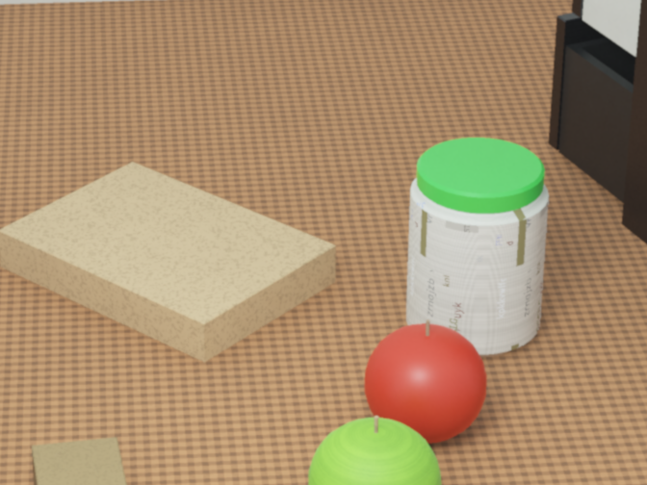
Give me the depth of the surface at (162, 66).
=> about 1.88 m
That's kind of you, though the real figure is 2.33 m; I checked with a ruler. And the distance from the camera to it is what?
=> 2.33 m
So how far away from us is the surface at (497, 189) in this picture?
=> about 1.79 m
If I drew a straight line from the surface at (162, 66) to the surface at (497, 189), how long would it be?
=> about 0.64 m
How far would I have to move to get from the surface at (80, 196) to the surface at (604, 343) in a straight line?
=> about 0.48 m
